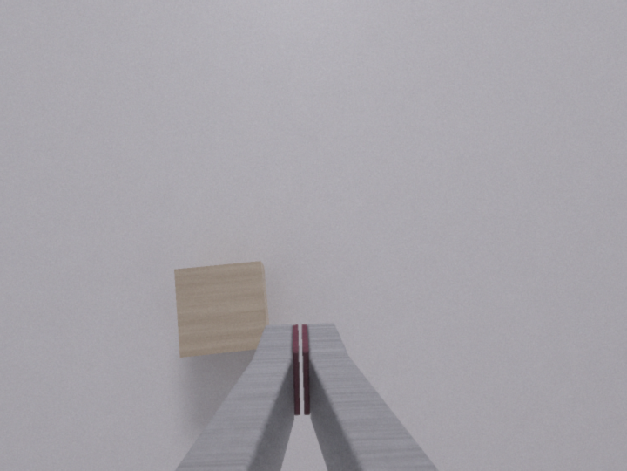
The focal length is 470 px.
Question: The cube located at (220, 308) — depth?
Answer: 0.197 m

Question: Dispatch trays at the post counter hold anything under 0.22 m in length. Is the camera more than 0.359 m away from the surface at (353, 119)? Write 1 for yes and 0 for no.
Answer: 0

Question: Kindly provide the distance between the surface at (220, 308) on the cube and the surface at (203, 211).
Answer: 0.062 m

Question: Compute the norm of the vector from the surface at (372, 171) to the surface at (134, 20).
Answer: 0.151 m

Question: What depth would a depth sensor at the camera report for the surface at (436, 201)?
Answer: 0.247 m

